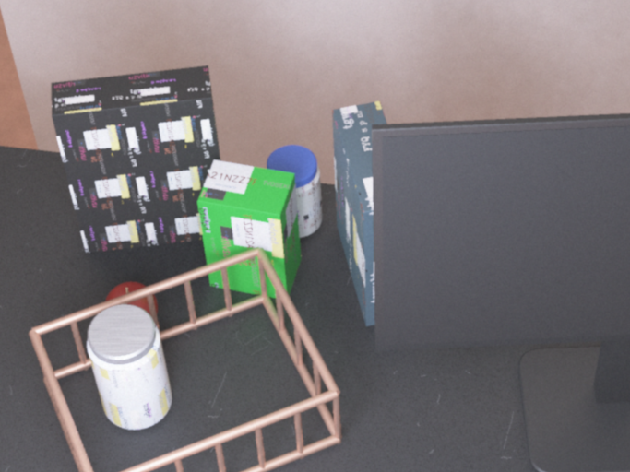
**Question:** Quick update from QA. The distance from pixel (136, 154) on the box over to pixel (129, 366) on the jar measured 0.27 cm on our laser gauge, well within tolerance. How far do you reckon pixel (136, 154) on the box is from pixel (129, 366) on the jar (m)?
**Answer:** I think there's been a mix-up: it looks like 0.27 m, not 0.27 cm.

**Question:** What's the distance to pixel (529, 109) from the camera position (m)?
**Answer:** 2.29 m

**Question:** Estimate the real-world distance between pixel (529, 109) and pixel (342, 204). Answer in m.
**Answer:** 0.57 m

